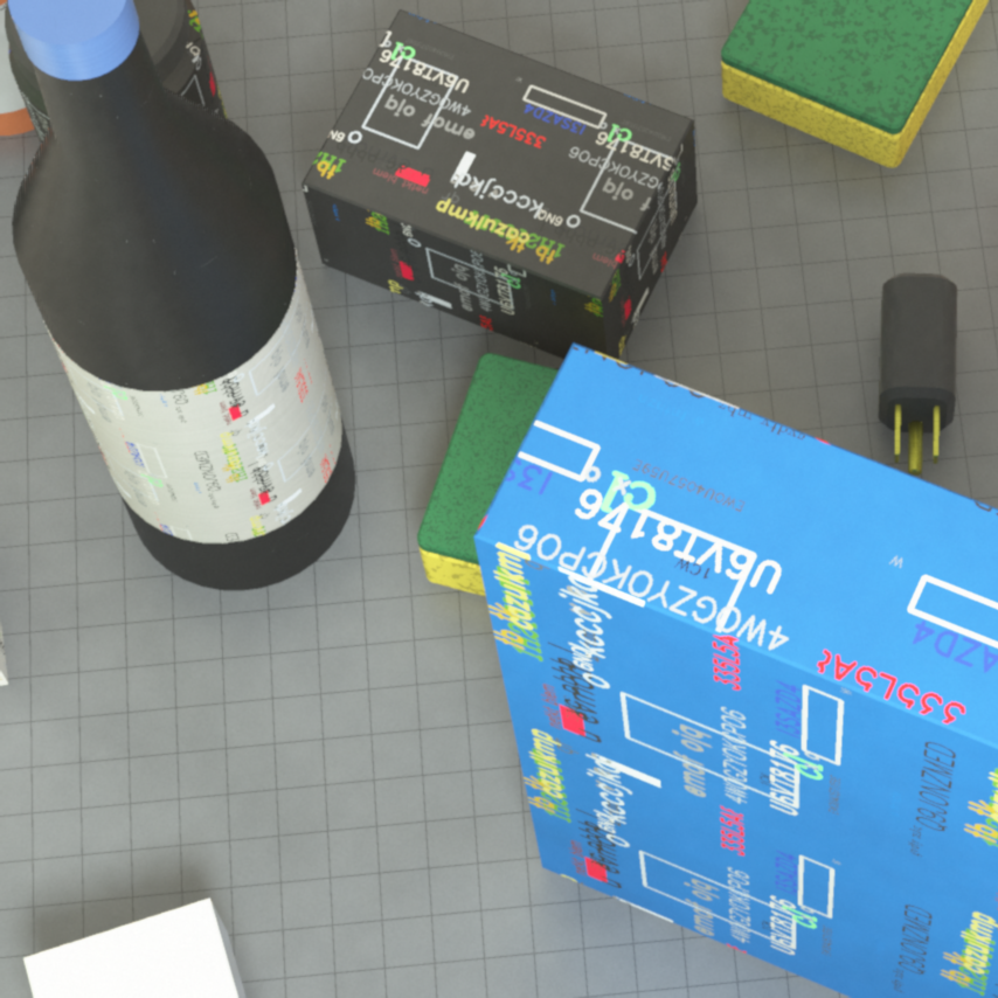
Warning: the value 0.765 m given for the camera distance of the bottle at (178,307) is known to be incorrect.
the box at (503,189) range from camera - 1.092 m.
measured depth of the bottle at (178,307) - 0.923 m.
